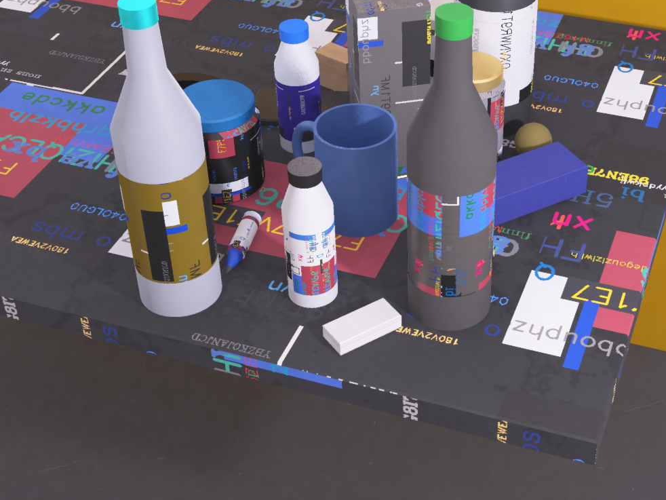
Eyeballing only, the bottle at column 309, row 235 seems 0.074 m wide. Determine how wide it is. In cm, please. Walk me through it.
Depth ≈ 108.6 cm
Opposite edges: (283, 233), (334, 230)
Apparent span = sqrt((334 - 283)^2 + (233 - 230)^2) = 51 px
Focal length ≈ 1230 px
True span = depth * apparent span / focal length = 108.6 * 51 / 1230 = 4.5 cm
